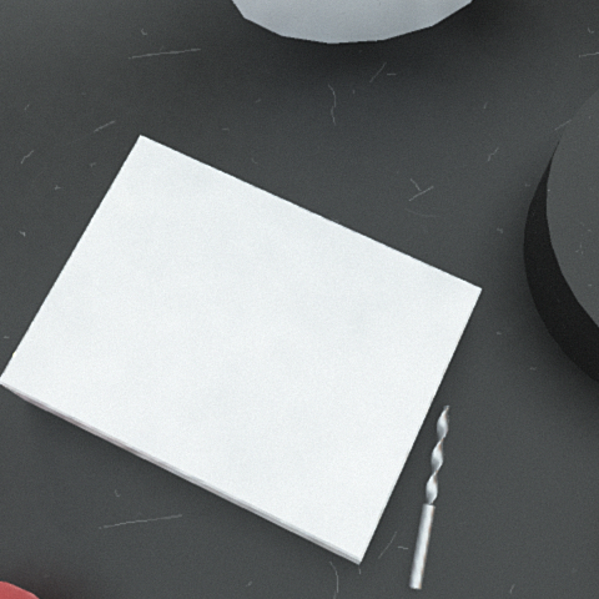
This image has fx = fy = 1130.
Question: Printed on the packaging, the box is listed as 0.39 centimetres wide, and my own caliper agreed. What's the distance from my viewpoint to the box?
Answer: about 36 centimetres

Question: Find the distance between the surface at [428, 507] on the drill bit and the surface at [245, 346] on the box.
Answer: about 8.2 centimetres

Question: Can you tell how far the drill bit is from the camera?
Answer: about 37.4 centimetres

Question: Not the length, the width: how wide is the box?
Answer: It looks closer to 12.5 centimetres, so I'd double-check that 0.39 centimetres.

